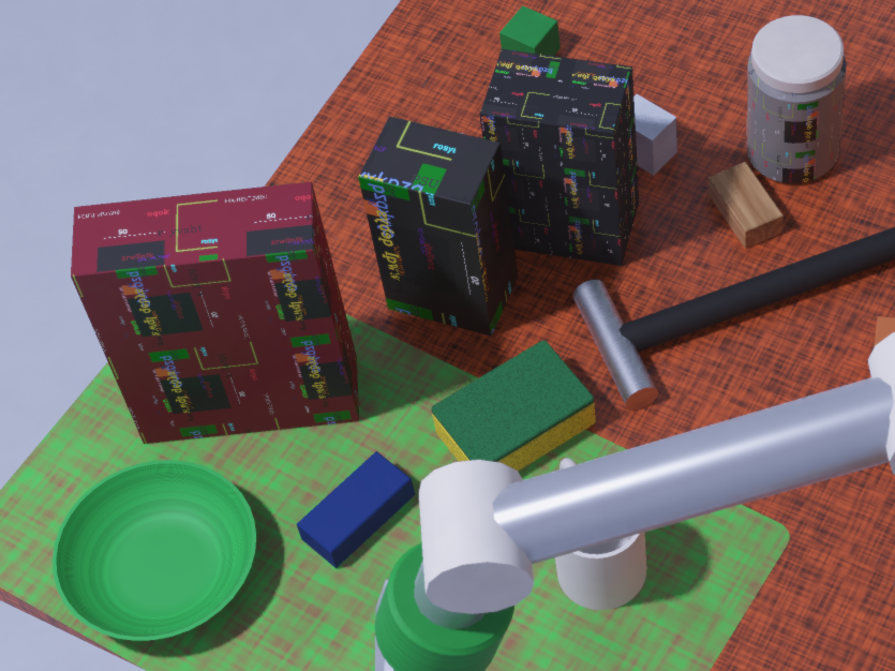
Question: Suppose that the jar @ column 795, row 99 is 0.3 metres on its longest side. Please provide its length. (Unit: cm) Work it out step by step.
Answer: Physical size = 30.0 cm, as given
No estimate is needed, so the answer is 30.0 cm.
